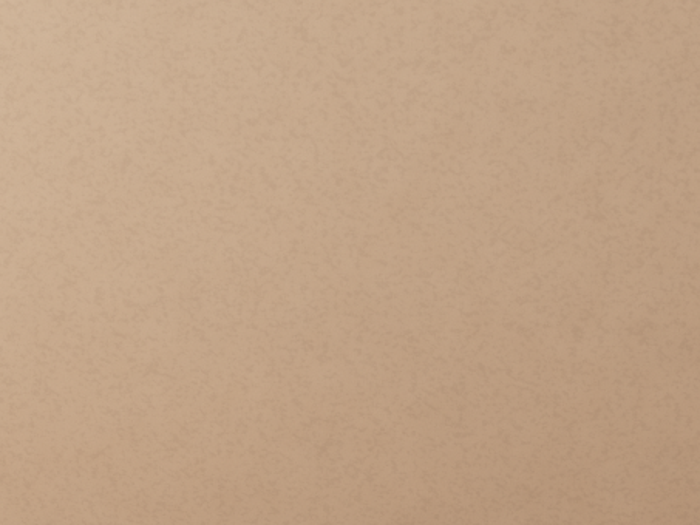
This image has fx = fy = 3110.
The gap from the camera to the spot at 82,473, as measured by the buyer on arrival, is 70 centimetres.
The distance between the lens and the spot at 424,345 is 66 centimetres.
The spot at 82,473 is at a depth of 70 centimetres.
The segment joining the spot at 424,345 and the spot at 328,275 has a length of 3 centimetres.
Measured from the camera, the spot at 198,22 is 61 centimetres away.
